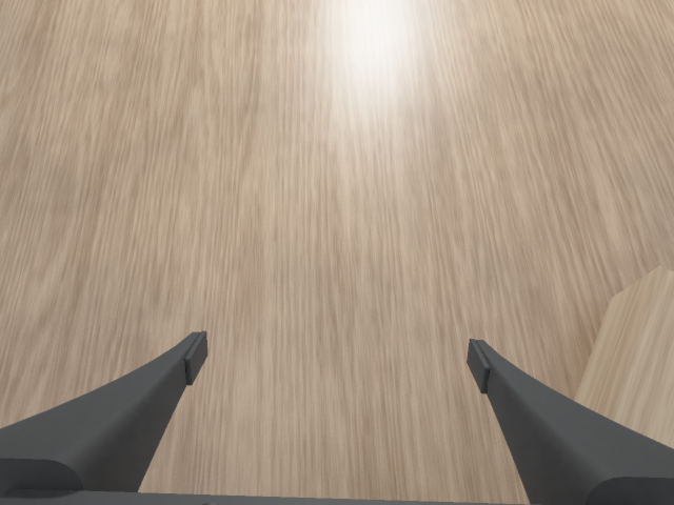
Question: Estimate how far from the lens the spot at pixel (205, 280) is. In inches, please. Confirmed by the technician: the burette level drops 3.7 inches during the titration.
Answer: The spot at pixel (205, 280) sits about 8 inches away.

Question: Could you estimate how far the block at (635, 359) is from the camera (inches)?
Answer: Estimated at 6 inches.

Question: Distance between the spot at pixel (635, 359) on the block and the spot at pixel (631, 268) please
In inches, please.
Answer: Somewhere around 2.5 inches.

